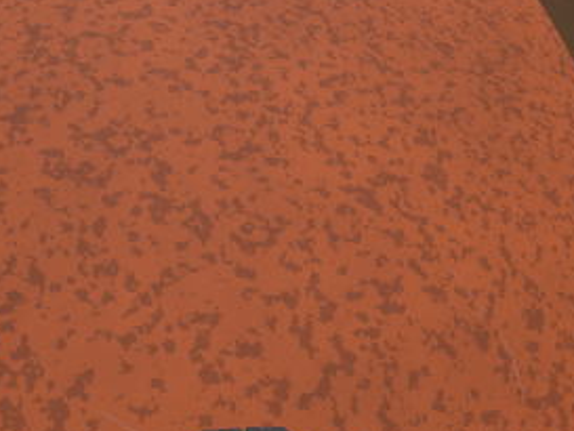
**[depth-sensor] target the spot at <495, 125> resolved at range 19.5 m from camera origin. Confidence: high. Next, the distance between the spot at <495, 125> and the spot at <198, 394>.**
14.1cm.

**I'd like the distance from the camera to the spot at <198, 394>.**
11.5cm.

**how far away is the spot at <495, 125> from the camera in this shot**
19.5 m can't be right. It looks like about 19.5cm.

